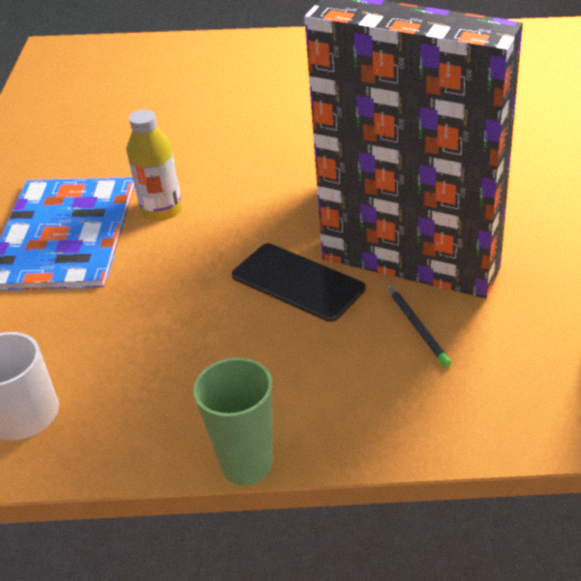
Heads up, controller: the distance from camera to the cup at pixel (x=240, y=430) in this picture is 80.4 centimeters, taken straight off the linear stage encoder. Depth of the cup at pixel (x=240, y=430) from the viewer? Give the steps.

Depth ≈ 80.4 cm, as given
Answer: 80.4 cm
